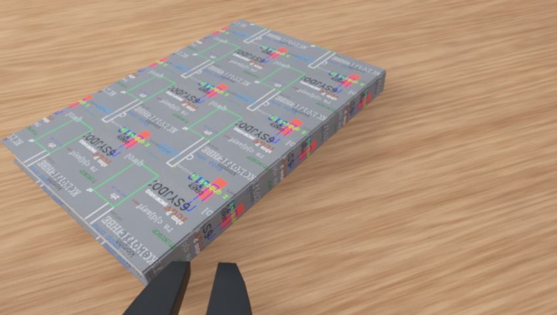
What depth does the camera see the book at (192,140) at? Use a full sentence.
The depth at the book at (192,140) is 22 centimetres.

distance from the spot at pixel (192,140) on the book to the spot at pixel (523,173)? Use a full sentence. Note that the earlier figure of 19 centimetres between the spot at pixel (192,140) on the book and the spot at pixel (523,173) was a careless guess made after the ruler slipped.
A straight line from the spot at pixel (192,140) on the book to the spot at pixel (523,173) would be 18 centimetres long.

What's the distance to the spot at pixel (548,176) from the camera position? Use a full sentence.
The camera sees the spot at pixel (548,176) at a depth of 22 centimetres.

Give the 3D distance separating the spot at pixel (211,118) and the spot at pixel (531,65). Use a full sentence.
The direct distance between the spot at pixel (211,118) and the spot at pixel (531,65) works out to 23 centimetres.

